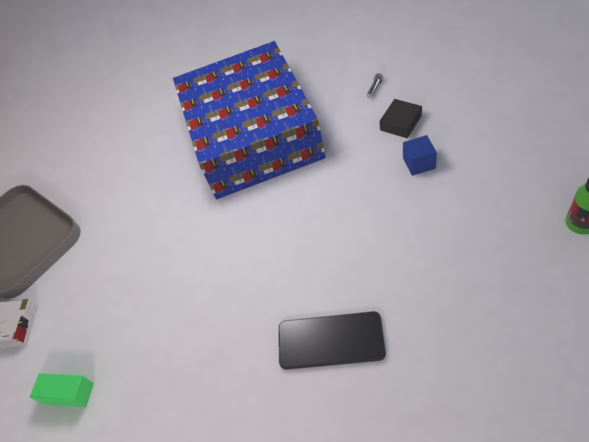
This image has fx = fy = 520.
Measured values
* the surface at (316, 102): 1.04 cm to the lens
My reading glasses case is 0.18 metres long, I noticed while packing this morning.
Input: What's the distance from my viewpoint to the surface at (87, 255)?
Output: ~0.92 metres
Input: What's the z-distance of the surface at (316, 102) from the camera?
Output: It looks closer to 1.04 metres, so I'd double-check that 1.04 cm.
